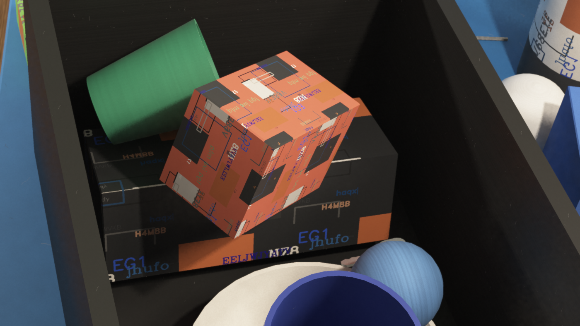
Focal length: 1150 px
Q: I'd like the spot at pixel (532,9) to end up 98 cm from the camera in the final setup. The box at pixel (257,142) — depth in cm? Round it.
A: ~63 cm
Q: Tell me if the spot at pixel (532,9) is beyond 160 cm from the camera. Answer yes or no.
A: No
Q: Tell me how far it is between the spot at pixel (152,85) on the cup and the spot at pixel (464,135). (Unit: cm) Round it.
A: ~19 cm
